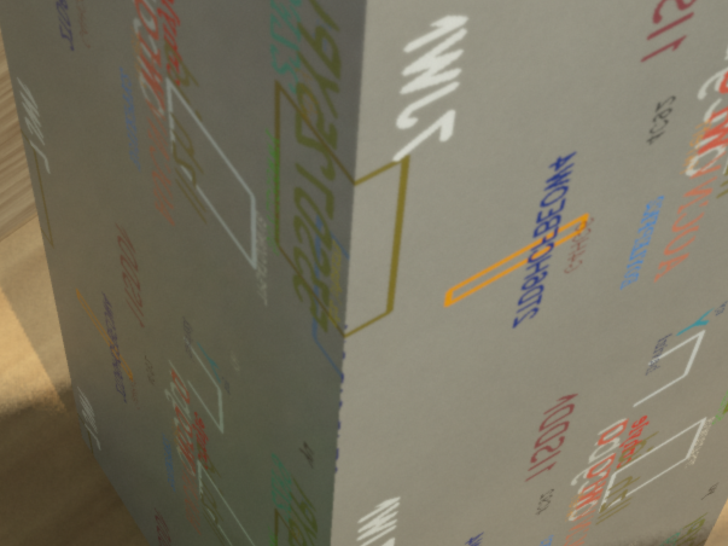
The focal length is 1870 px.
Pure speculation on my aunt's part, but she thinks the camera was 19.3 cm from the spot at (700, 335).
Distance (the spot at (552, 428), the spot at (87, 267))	6.9 cm.
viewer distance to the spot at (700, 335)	22.1 cm.
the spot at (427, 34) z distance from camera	13.1 cm.
